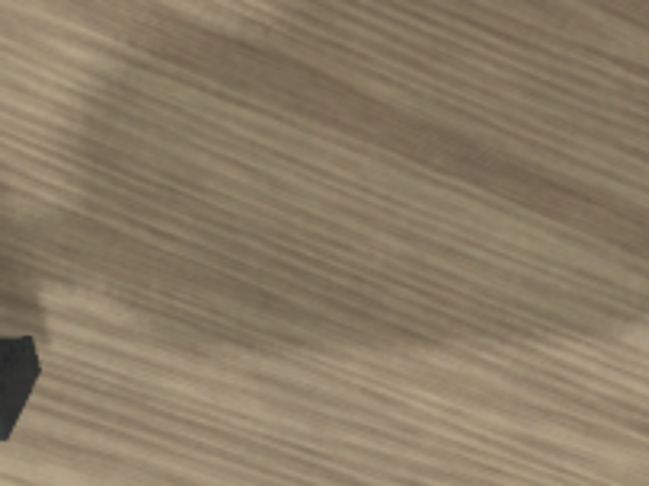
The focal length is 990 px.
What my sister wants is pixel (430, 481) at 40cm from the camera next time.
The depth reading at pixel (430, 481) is 19cm.
